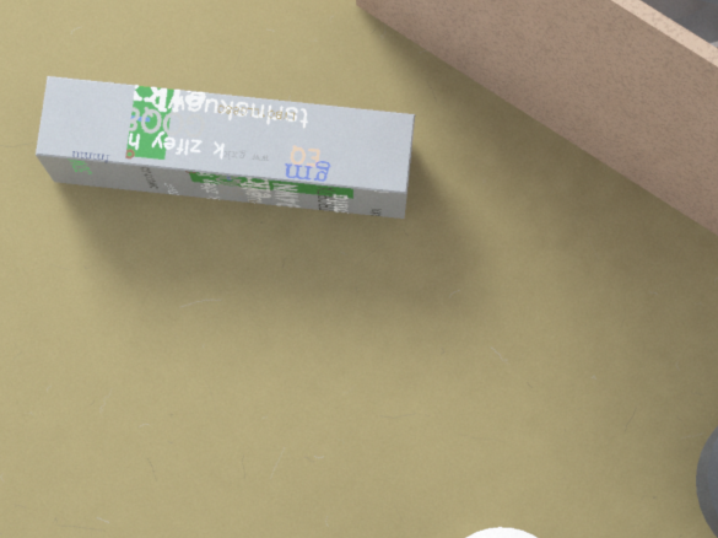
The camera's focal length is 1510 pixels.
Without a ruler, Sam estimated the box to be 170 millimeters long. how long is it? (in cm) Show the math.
Distance: about 73.1 cm
Endpoints: (39, 128), (409, 166)
Span in the image = sqrt((409 - 39)^2 + (166 - 128)^2) = 372 px
True span = distance * span in the image / focal length = 73.1 * 372 / 1510 = 18.0 cm
